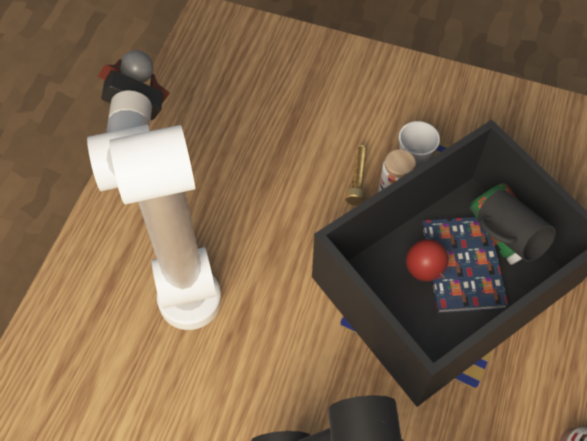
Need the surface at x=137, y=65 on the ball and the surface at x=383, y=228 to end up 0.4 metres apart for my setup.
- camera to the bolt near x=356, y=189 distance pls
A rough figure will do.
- 1.5 metres
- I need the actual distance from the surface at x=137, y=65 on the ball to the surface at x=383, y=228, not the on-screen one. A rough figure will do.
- 0.5 metres
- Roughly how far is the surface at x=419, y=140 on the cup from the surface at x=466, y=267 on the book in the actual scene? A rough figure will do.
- 0.3 metres
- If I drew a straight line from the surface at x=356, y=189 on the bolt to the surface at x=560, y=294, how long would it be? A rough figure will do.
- 0.4 metres
